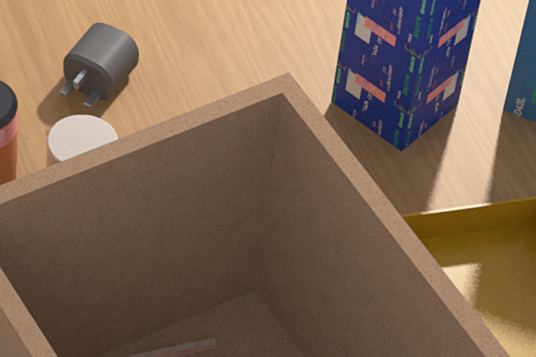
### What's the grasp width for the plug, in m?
Somewhere near 0.06 m.

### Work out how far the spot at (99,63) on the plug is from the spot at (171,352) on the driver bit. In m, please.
They're about 0.26 m apart.

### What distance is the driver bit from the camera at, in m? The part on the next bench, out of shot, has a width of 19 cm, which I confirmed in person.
1.79 m, roughly.

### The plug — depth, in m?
1.92 m, roughly.

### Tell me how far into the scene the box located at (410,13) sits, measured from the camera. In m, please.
Looks like 1.82 m.

